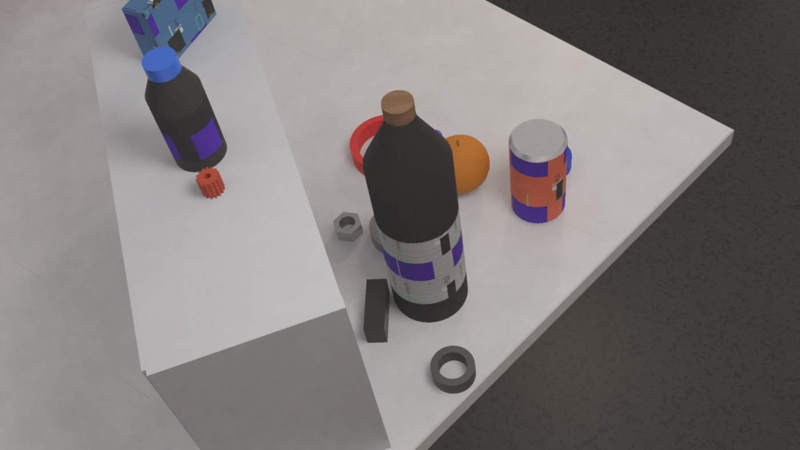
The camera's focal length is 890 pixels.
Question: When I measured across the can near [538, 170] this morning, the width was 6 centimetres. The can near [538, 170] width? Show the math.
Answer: Real span = 6.0 cm (from the question)
Answer: 6.0 cm
